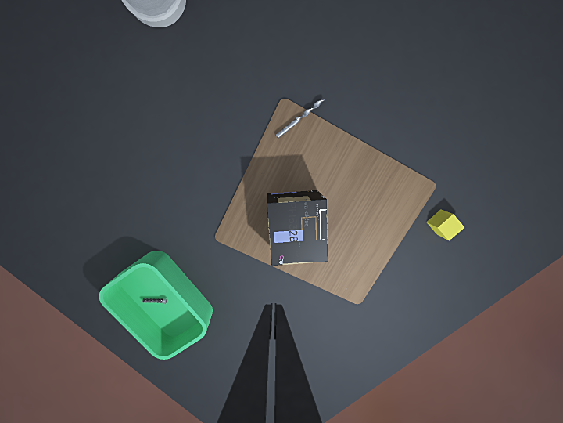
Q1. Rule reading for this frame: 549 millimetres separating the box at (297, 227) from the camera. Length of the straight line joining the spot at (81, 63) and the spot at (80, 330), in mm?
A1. 1844 millimetres

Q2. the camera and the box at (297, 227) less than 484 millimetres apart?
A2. no

